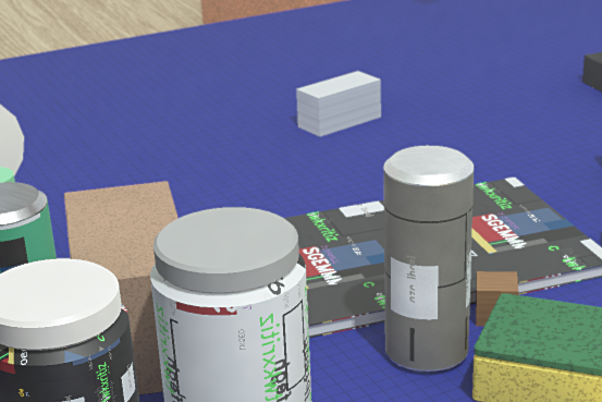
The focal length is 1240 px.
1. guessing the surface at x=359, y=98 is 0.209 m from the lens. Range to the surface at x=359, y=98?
1.149 m.
